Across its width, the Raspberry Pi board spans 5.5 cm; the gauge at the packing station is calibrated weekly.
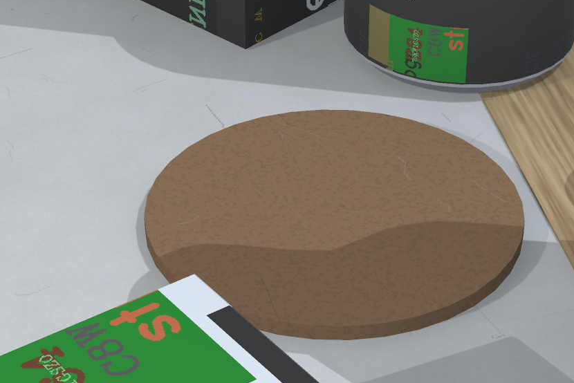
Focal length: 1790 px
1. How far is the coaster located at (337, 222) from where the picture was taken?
43.2 cm
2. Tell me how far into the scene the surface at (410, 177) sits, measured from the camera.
44.9 cm
